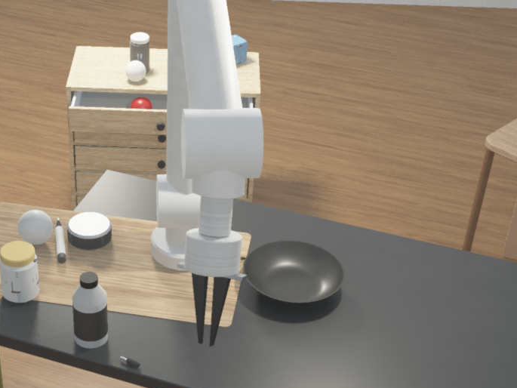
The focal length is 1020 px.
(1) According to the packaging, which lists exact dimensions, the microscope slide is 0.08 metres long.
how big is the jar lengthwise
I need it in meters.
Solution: Estimated 0.11 metres.
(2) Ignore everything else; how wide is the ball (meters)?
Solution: It measures about 0.06 metres.
